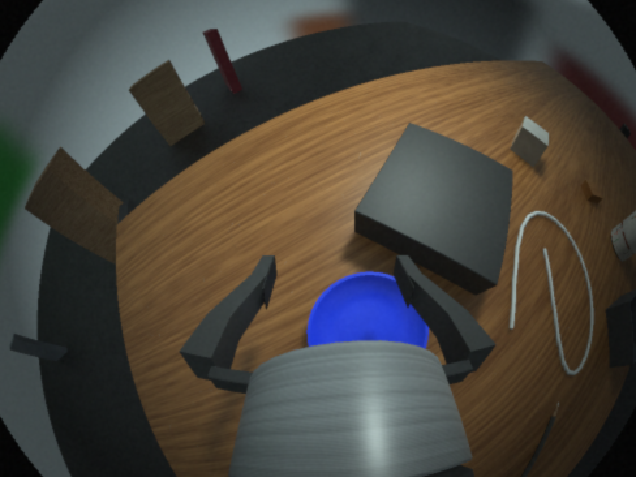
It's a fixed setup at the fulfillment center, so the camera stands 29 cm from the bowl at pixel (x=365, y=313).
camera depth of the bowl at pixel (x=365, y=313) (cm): 29
